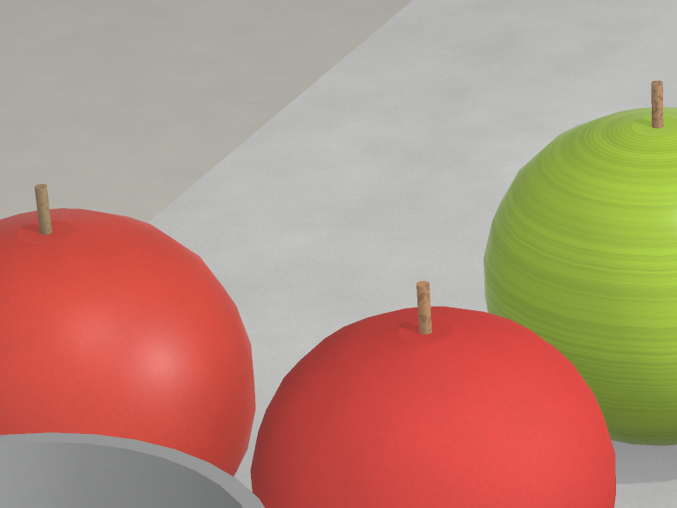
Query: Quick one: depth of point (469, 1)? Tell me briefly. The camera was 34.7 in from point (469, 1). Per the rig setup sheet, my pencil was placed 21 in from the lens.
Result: Point (469, 1) is at a depth of 34.7 in.
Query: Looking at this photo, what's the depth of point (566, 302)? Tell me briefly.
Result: The distance from the camera to point (566, 302) is 22.6 in.
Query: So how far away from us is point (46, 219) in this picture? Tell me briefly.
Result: The scene depth at point (46, 219) is 21.8 in.
